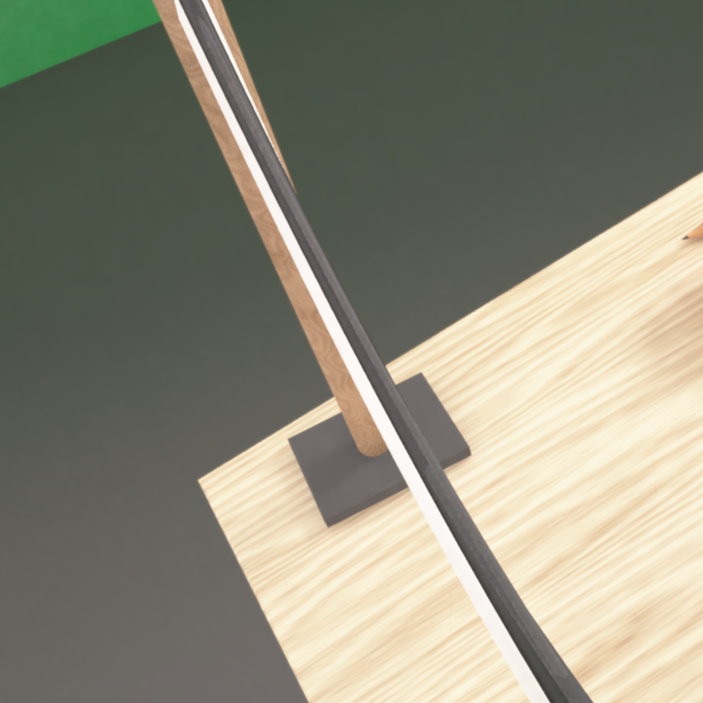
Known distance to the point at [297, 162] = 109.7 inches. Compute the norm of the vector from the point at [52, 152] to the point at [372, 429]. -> 114.7 inches.
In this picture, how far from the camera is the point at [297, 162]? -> 109.7 inches.
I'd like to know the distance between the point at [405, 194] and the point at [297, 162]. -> 17.6 inches.
